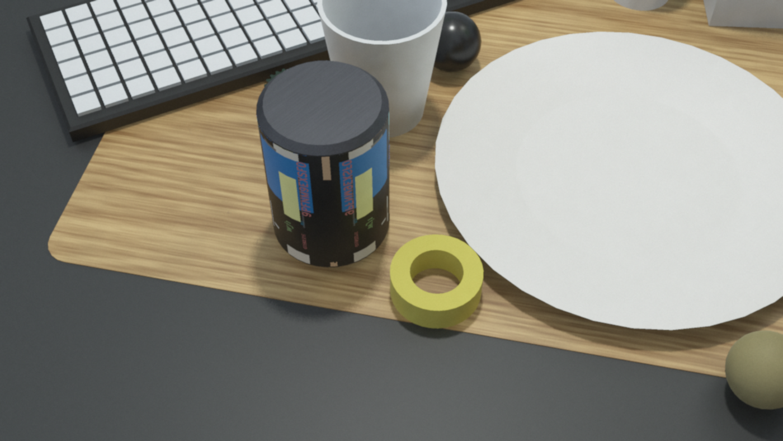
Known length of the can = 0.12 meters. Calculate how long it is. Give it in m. 0.12 meters.
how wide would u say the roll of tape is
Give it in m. 0.052 meters.
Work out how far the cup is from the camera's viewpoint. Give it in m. 0.586 meters.
